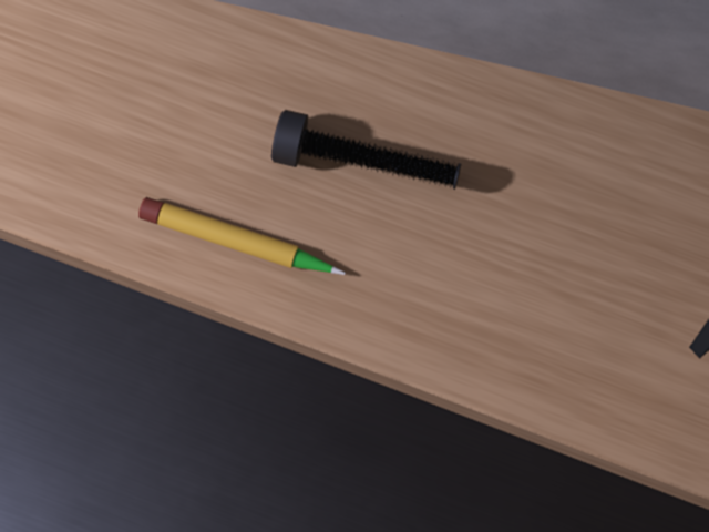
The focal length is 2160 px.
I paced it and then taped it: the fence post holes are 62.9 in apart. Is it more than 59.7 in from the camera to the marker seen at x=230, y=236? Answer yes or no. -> No
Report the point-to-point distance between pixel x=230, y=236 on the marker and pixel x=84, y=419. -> 33.9 in
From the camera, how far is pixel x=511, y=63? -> 48.1 in
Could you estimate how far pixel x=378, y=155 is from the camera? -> 46.9 in
